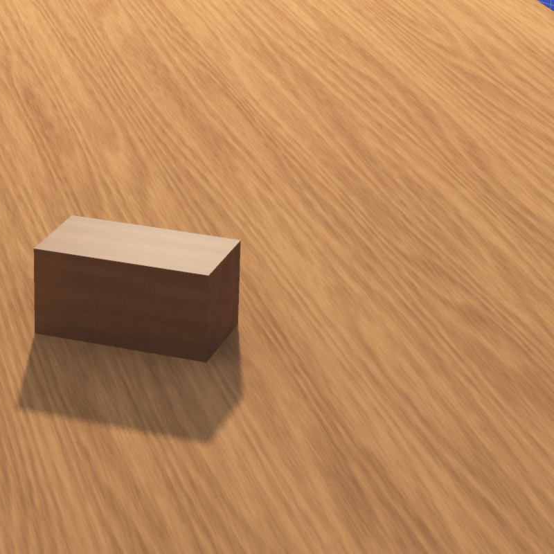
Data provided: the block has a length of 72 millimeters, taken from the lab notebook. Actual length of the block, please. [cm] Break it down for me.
Actual size: about 7.2 cm (as stated)
No estimate is needed, so the answer is 7.2 cm.
